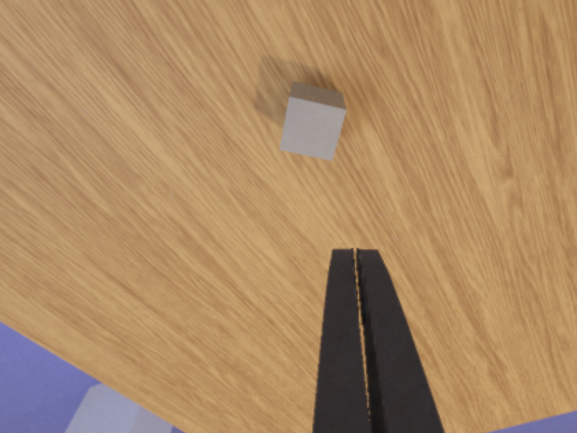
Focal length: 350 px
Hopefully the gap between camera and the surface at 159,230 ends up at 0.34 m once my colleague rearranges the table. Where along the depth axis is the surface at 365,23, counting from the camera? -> 0.23 m
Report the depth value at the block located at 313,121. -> 0.235 m
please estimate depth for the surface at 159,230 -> 0.353 m
